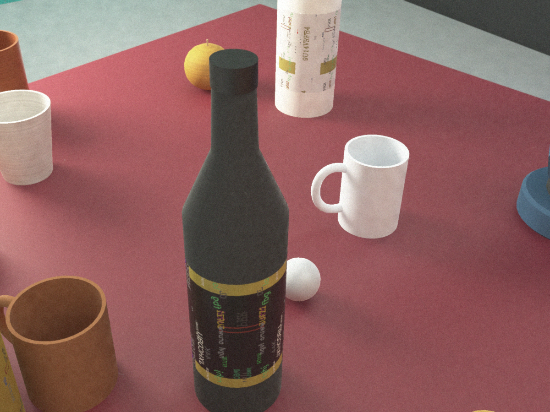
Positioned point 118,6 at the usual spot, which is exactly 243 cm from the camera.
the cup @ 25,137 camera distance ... 58.4 cm
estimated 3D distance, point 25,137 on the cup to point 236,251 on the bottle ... 33 cm
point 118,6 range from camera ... 243 cm
